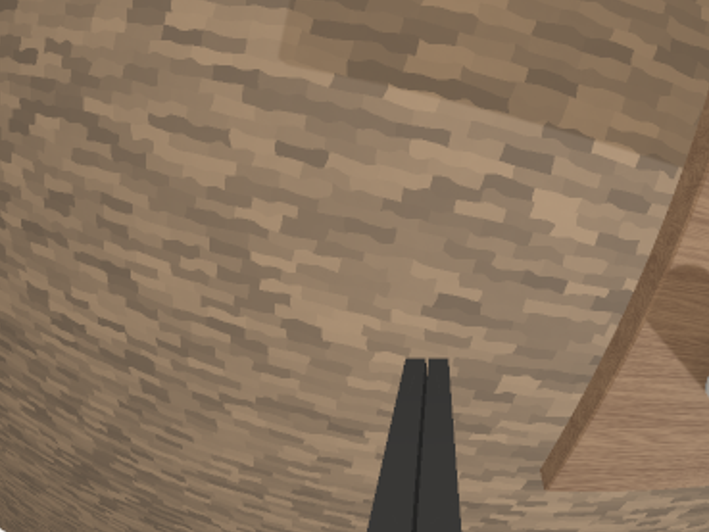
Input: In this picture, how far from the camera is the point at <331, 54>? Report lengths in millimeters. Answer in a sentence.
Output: It's roughly 902 millimetres from the lens.
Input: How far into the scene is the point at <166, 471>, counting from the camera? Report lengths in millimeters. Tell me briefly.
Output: Close to 1726 millimetres.
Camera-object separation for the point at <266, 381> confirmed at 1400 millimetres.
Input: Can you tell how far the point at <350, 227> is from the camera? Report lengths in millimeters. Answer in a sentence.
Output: The camera is 1114 millimetres from the point at <350, 227>.
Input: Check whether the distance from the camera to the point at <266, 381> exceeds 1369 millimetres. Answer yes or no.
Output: Yes.
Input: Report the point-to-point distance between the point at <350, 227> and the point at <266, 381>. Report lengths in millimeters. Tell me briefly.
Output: 603 millimetres
